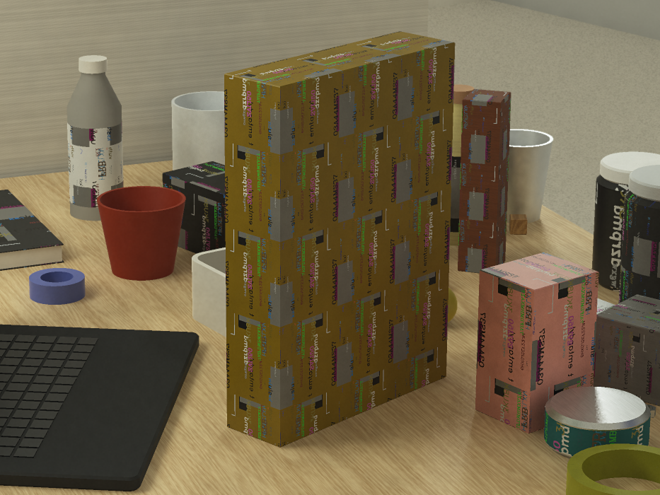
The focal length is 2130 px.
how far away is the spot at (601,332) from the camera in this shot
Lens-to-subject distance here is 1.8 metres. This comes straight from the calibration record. 1.8 metres.
